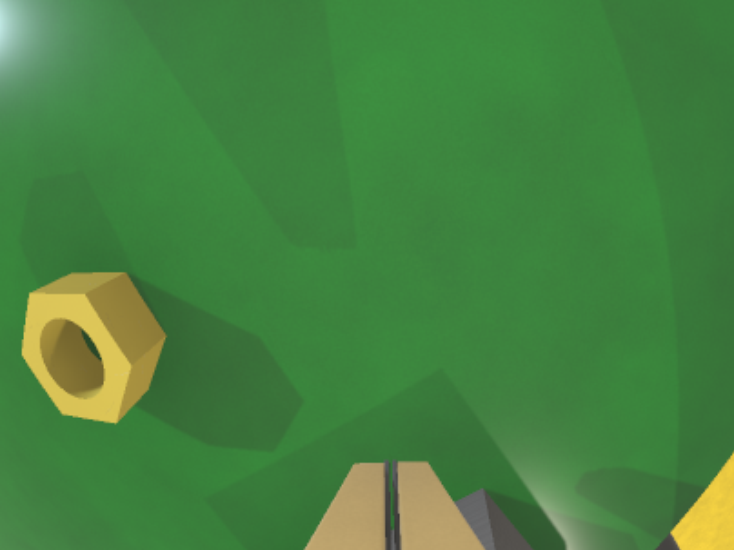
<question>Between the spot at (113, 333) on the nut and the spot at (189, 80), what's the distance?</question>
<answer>Roughly 67 millimeters in a straight line.</answer>
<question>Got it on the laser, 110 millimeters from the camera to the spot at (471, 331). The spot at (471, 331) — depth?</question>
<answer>The stated value is 110 millimeters.</answer>
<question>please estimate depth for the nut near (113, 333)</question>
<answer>The depth is 98 millimeters.</answer>
